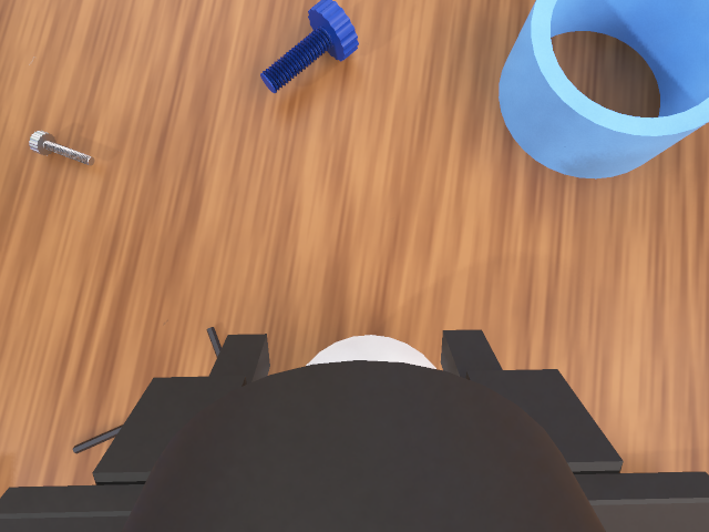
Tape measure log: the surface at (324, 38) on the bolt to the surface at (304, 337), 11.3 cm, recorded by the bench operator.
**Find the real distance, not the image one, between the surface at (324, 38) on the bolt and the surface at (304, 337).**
11.3 cm.

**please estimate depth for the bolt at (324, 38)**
About 17.1 cm.

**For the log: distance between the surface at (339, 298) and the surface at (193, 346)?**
About 5.7 cm.

